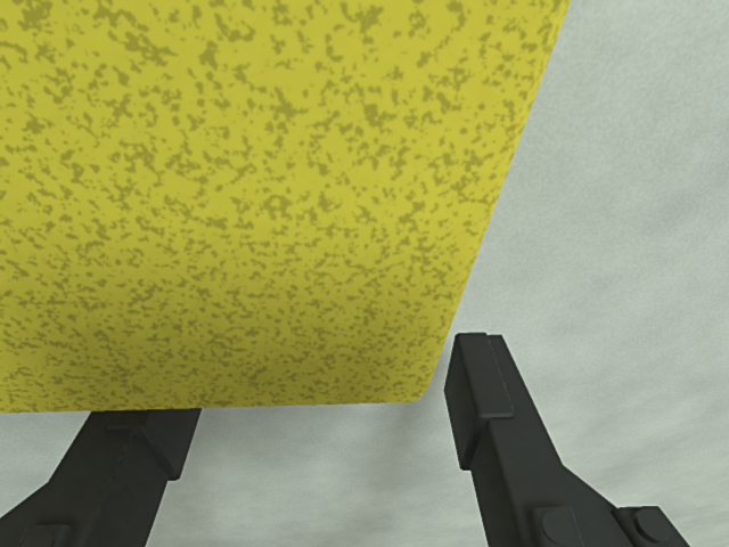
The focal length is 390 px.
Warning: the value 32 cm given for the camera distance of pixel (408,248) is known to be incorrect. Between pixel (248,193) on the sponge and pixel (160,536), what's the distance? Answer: Looks like 23.7 cm.
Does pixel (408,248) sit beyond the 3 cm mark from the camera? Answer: Yes.
